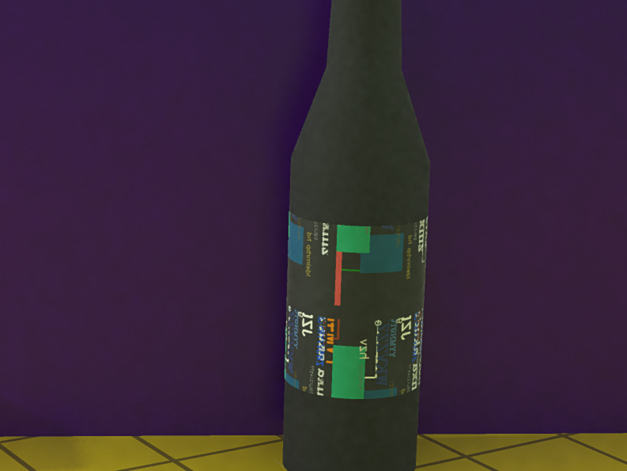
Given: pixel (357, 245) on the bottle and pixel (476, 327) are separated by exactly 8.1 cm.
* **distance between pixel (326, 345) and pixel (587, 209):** 11.1 cm
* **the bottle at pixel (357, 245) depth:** 49.1 cm
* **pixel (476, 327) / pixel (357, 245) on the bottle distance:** 8.1 cm
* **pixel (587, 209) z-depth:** 54.9 cm
